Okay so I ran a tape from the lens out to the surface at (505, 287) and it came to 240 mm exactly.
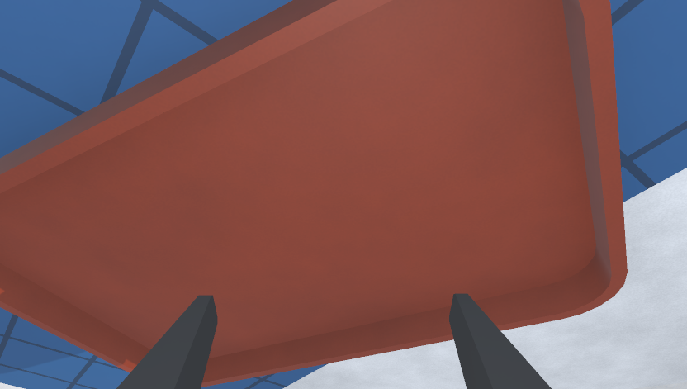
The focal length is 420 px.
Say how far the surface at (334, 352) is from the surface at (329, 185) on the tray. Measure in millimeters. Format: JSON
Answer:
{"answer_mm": 136}
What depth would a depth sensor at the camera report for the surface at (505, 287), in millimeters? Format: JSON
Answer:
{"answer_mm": 240}
